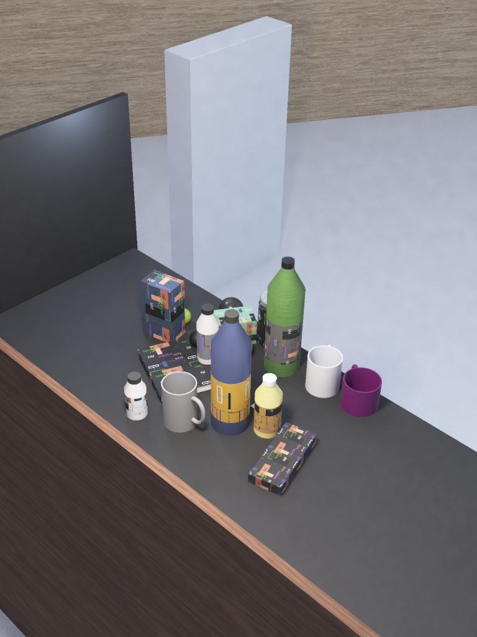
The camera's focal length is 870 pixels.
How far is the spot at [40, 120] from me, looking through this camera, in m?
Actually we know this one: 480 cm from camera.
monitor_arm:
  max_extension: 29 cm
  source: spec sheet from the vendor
4.8 m
